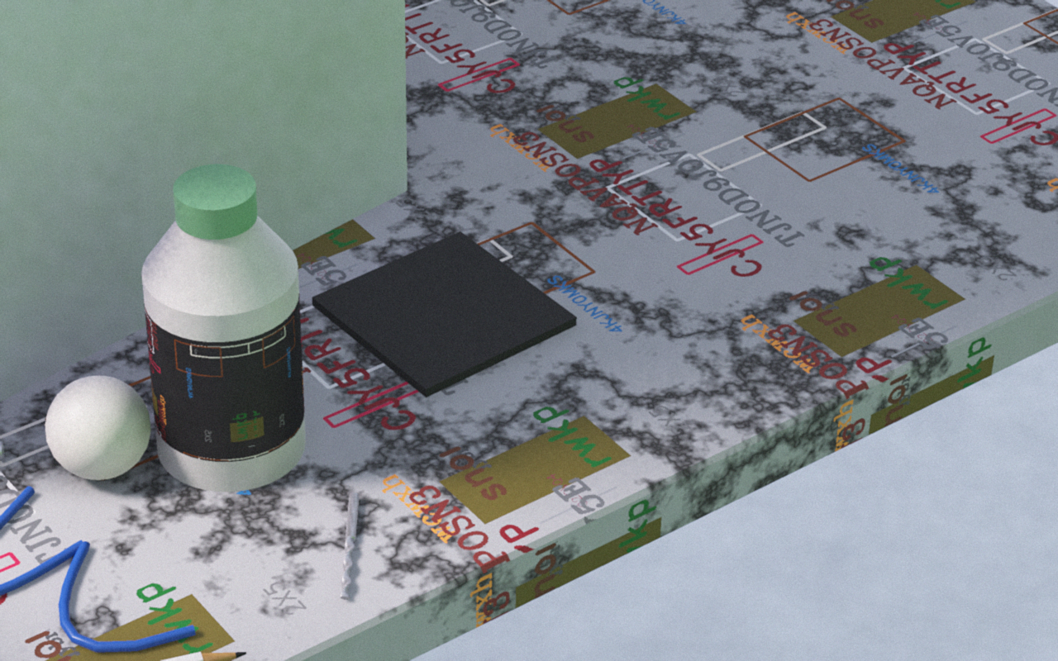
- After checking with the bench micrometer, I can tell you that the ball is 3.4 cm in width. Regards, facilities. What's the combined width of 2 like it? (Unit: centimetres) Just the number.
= 6.8
